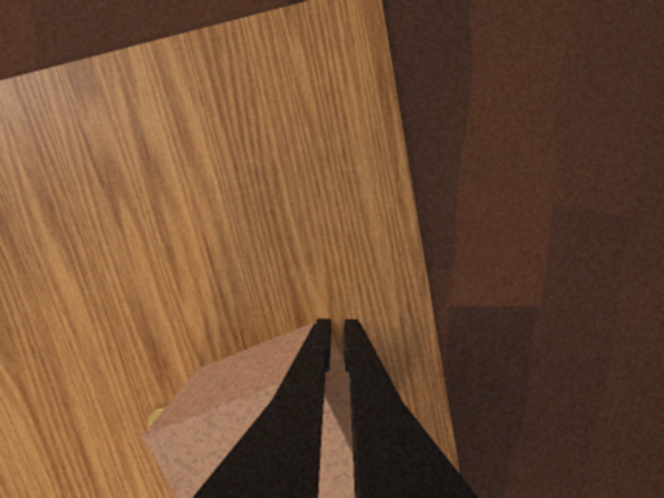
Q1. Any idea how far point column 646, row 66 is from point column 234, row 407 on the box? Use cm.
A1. They're about 23.9 centimetres apart.

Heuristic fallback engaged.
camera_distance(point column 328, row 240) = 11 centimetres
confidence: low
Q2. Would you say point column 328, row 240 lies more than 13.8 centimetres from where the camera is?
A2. yes

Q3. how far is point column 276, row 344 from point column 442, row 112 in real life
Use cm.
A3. ~14.4 centimetres

